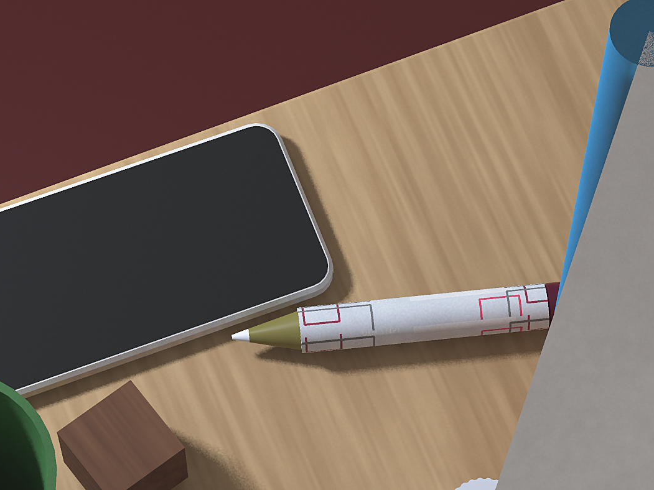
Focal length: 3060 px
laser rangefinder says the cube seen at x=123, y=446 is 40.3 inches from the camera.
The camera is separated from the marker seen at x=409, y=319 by 41.7 inches.
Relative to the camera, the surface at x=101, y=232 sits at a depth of 42.5 inches.
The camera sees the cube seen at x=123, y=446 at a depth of 40.3 inches.
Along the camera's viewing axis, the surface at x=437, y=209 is 43 inches out.
